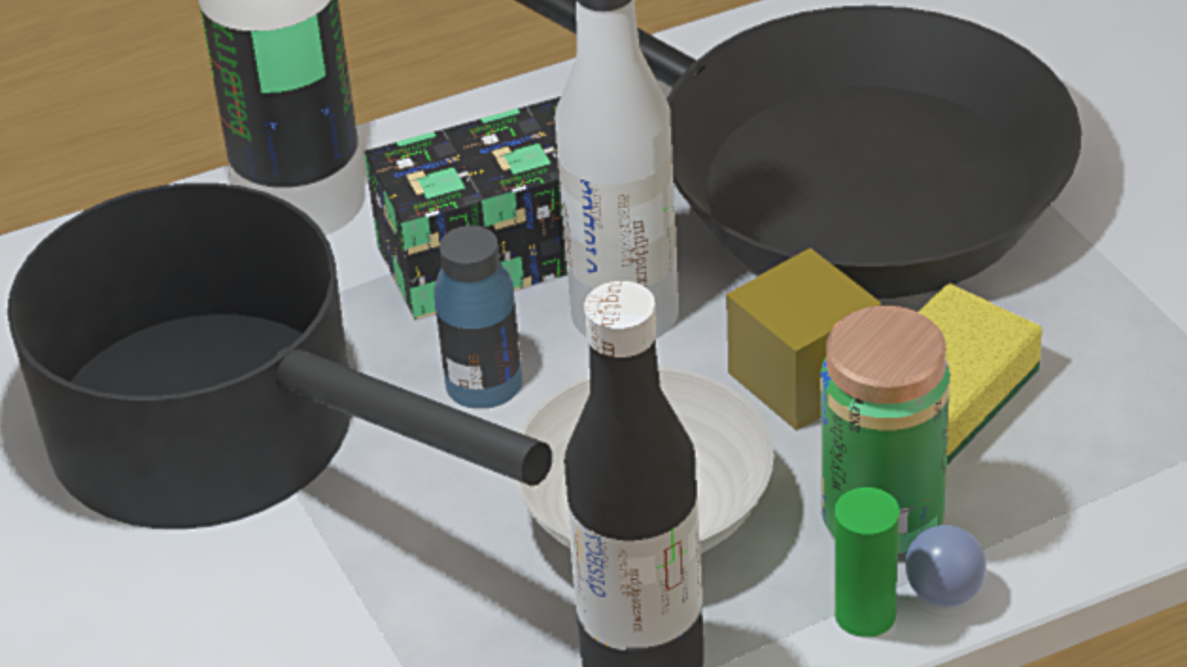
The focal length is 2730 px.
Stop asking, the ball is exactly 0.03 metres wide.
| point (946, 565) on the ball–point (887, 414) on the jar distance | 0.06 metres. |
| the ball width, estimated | 0.03 metres. |
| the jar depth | 1.02 metres. |
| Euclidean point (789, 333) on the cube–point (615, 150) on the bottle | 0.1 metres. |
